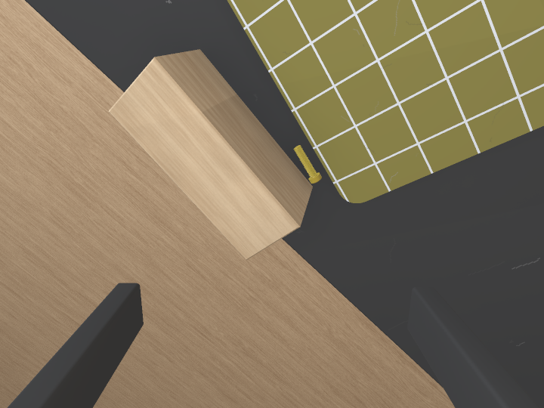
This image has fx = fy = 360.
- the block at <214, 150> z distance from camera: 17.4 centimetres
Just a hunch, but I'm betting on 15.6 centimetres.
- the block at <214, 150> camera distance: 17.4 centimetres
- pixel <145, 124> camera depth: 17.6 centimetres
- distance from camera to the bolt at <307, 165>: 21.8 centimetres
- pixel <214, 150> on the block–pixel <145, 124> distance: 3.7 centimetres
